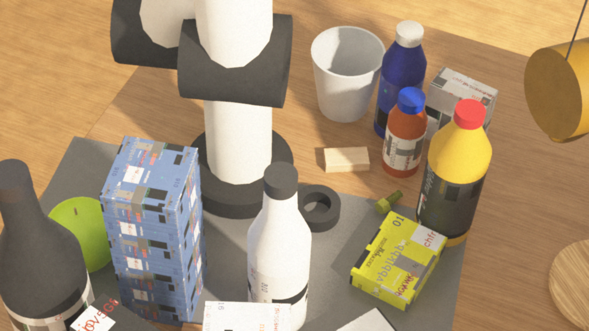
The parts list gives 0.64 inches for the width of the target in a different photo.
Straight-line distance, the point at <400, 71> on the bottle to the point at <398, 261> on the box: 8 inches.
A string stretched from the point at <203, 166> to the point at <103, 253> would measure 6 inches.
